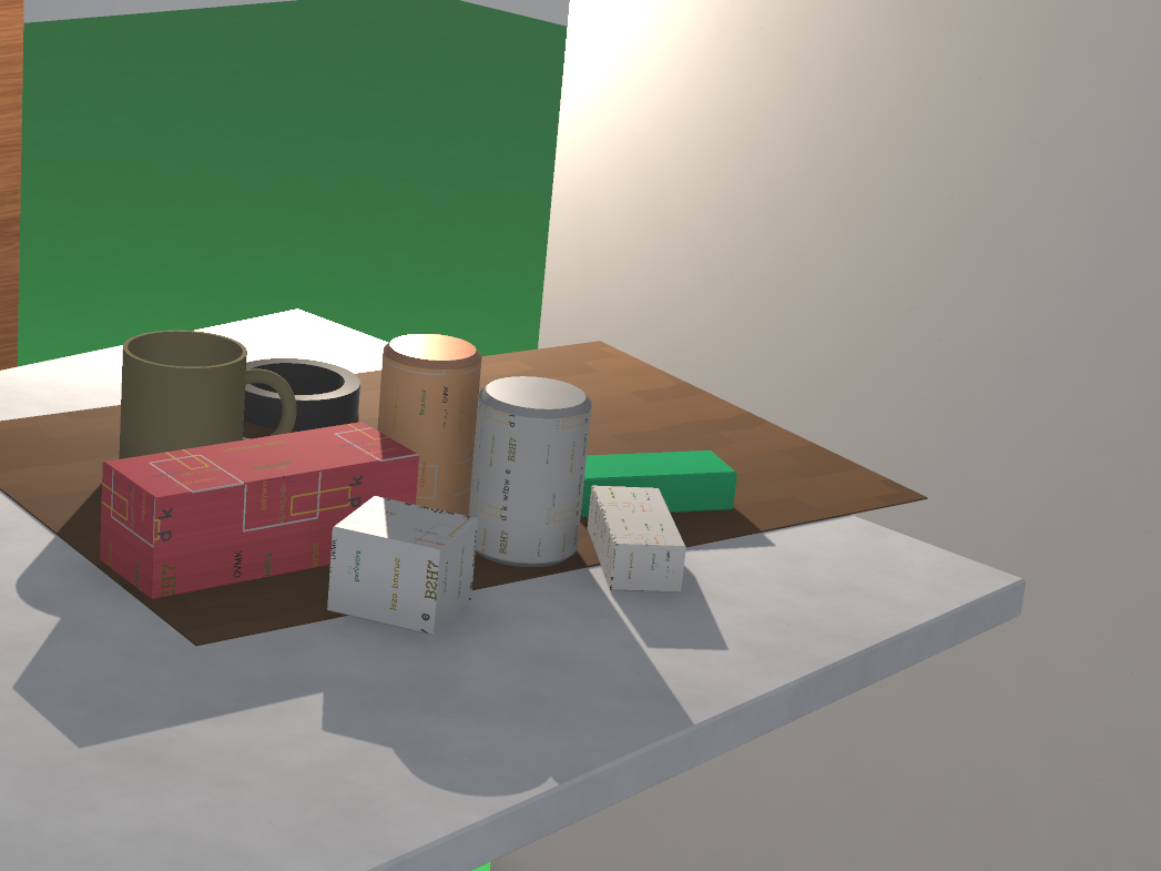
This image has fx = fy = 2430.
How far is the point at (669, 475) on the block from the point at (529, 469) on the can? 17 cm
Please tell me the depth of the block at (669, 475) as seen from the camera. 170 cm
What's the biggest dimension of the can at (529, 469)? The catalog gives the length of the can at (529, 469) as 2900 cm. About 12 cm, going by the photo. Is 2900 cm a typo?
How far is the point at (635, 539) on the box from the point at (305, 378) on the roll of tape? 41 cm
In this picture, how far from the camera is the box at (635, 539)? 157 cm
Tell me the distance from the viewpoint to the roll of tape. 188 cm
